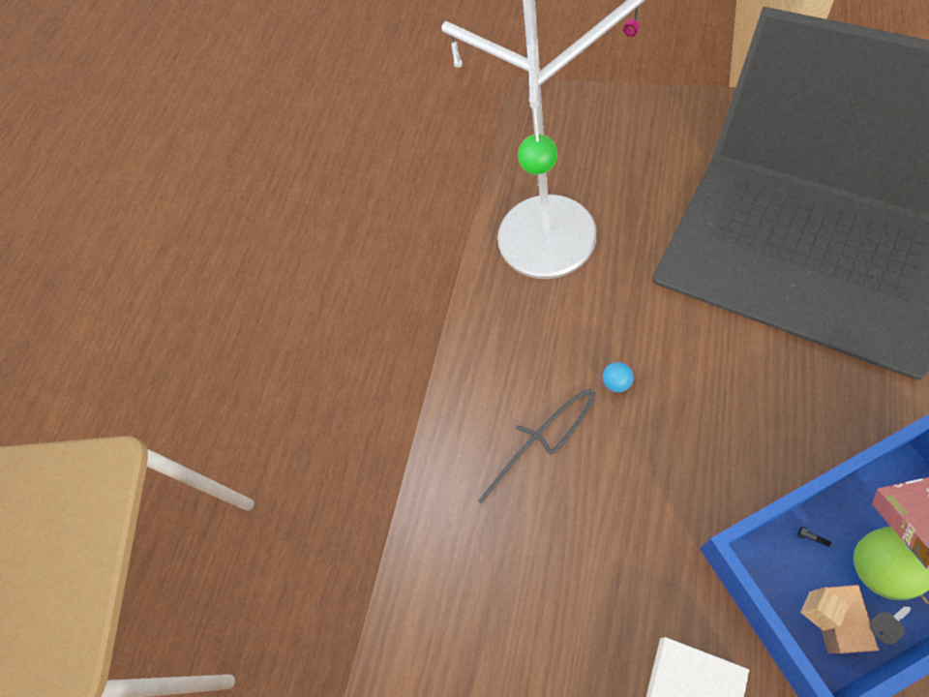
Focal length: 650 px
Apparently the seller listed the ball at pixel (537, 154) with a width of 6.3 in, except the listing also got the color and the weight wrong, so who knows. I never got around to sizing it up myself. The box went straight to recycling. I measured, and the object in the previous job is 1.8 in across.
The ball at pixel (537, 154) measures 1.6 in across.
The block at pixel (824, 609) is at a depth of 26 in.
